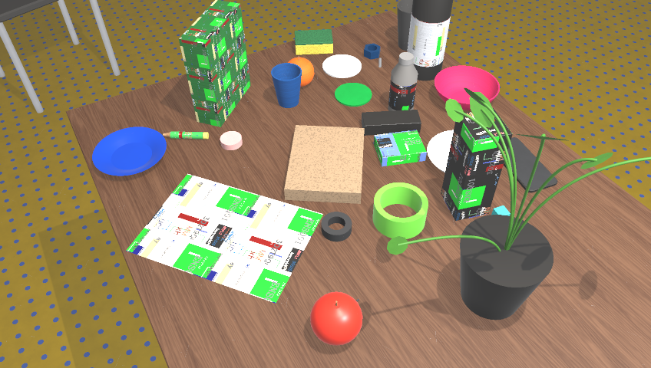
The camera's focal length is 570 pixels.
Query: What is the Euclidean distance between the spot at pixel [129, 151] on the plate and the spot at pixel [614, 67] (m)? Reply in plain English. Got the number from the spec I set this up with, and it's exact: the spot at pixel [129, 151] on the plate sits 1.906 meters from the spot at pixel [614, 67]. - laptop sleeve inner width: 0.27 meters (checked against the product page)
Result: It's 1.906 meters.
